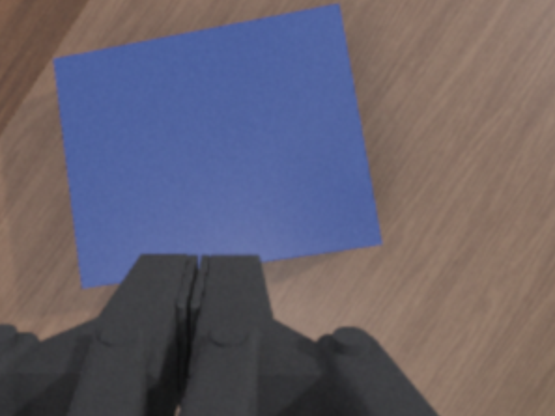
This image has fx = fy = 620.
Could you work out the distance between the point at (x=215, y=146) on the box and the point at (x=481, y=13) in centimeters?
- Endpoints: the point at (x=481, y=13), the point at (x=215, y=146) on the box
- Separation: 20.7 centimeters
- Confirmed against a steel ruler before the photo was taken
20.7 centimeters.
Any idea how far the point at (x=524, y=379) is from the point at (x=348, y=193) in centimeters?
About 17.8 centimeters.
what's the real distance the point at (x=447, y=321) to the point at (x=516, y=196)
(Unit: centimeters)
About 9.5 centimeters.
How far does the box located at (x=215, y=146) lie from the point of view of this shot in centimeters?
About 37.2 centimeters.
